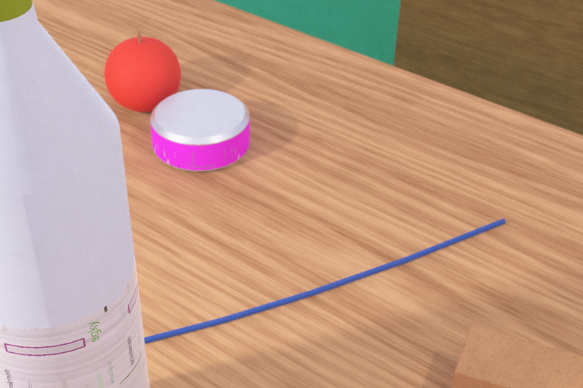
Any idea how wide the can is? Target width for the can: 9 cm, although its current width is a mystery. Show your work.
Distance ≈ 78.3 cm
Endpoints: (151, 130), (249, 130)
Apparent span = 249 - 151 = 98 px
Focal length ≈ 930 px
Real span = distance · apparent span / focal length = 78.3 · 98 / 930 = 8.3 cm
